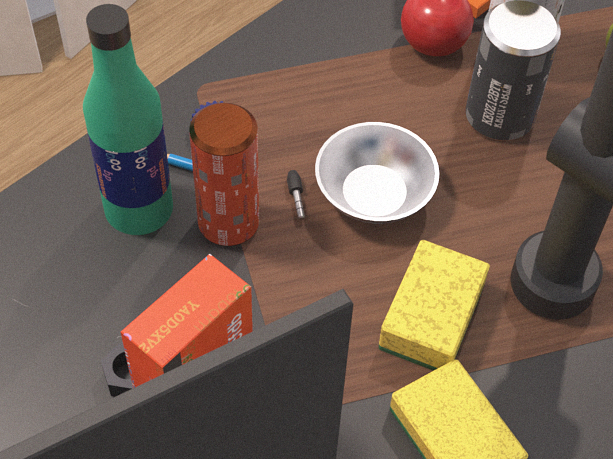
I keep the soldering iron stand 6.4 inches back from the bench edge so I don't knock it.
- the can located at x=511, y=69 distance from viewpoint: 38.5 inches
